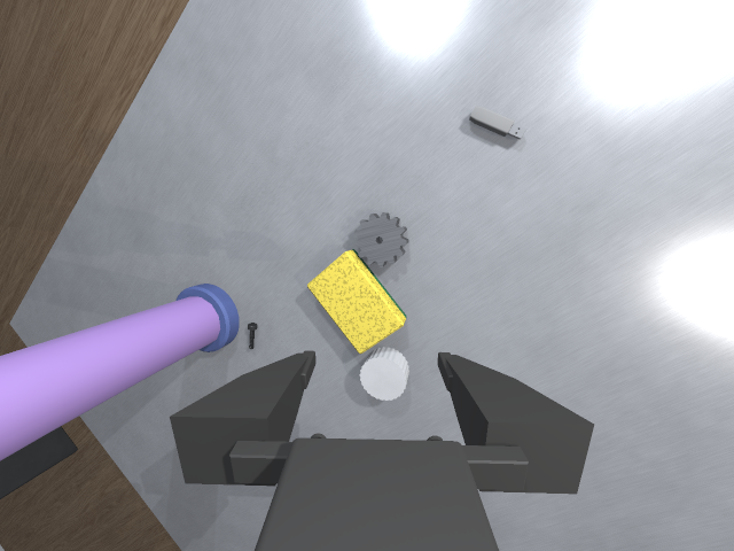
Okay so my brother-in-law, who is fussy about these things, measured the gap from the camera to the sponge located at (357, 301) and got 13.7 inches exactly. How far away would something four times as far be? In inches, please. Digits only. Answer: 54.8
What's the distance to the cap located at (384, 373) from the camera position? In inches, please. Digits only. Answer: 14.1
